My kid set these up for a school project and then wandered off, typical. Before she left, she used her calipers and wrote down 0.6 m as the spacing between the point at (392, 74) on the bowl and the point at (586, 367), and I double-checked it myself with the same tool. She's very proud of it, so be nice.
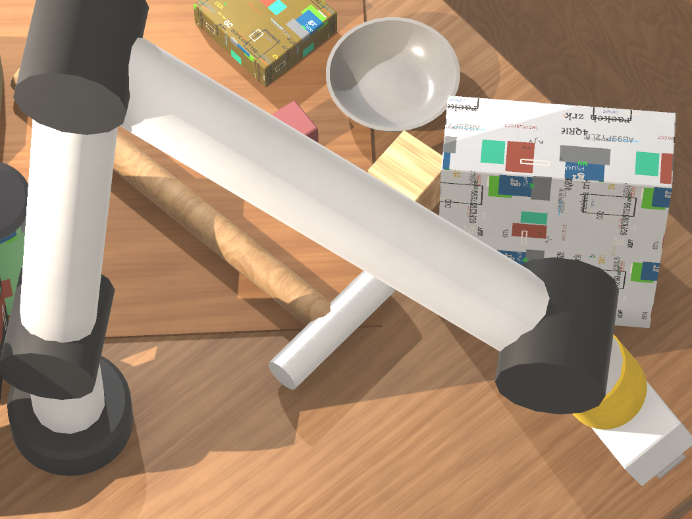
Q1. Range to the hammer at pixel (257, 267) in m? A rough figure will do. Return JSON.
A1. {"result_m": 2.5}

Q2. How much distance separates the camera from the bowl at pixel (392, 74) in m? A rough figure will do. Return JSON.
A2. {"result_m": 2.6}

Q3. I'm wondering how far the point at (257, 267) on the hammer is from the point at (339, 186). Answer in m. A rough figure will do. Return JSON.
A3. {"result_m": 0.5}

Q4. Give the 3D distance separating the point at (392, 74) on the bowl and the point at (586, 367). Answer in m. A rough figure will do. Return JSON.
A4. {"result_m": 0.6}

